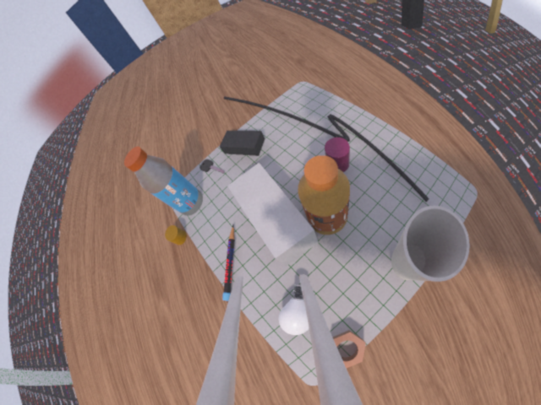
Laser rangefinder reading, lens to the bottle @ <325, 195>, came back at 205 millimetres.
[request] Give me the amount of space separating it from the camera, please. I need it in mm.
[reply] 205 millimetres
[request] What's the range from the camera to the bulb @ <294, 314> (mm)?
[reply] approx. 222 millimetres
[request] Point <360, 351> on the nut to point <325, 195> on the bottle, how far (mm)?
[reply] approx. 173 millimetres
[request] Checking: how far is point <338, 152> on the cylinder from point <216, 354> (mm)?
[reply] approx. 264 millimetres
